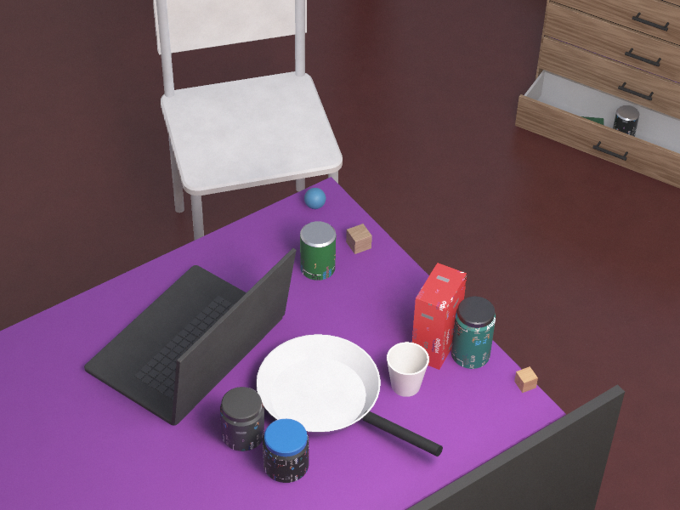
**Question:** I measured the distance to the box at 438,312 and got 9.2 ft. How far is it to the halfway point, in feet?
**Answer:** 4.6

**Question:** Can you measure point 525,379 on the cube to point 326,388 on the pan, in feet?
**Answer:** 1.3

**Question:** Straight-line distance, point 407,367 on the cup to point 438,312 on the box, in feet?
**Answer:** 0.5

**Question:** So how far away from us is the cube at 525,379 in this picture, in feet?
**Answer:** 9.4

